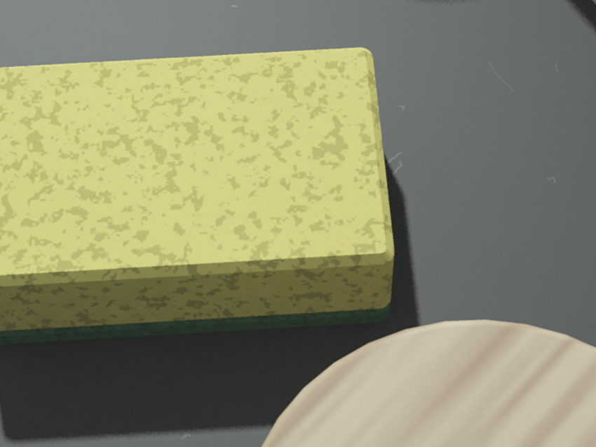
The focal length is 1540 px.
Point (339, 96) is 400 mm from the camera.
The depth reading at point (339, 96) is 400 mm.
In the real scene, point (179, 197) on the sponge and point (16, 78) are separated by 59 mm, point to point.
